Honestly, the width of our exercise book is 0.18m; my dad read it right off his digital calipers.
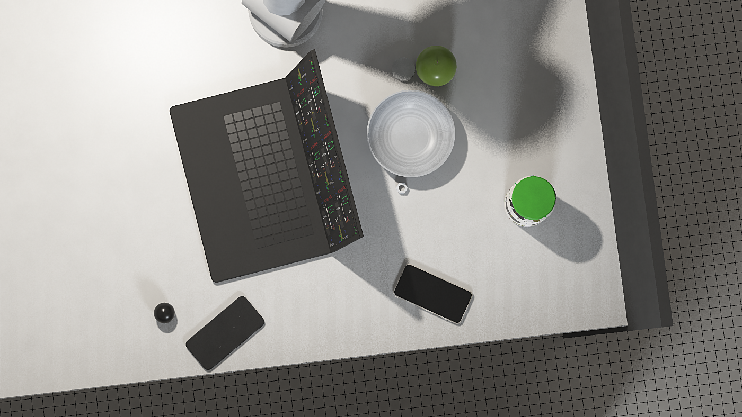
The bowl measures 0.17m across.
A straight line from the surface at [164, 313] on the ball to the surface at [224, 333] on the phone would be 0.12m long.
